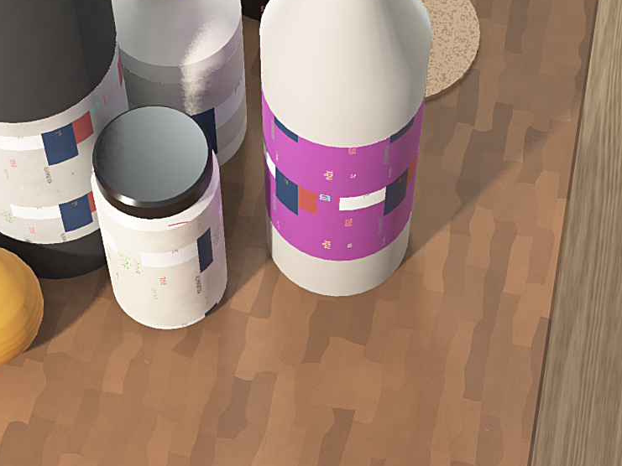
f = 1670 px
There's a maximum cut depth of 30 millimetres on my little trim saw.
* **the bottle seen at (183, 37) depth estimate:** 818 millimetres
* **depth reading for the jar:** 763 millimetres
